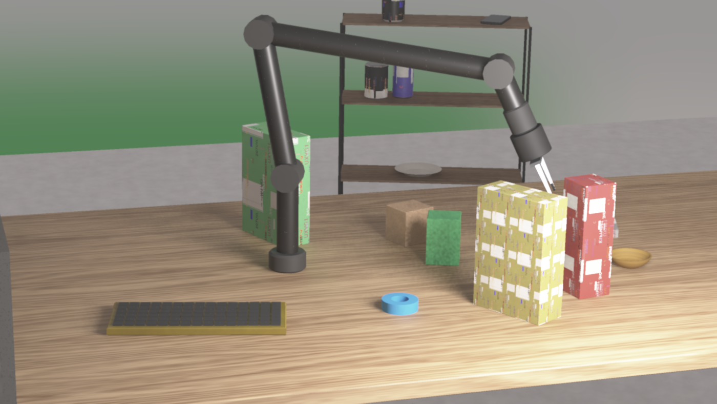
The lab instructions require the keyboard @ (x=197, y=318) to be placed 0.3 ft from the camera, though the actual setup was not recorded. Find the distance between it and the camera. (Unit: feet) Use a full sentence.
The distance between the lens and the keyboard @ (x=197, y=318) is 8.8 ft.
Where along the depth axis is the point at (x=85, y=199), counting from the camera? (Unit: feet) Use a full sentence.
The depth at the point at (x=85, y=199) is 21.4 ft.
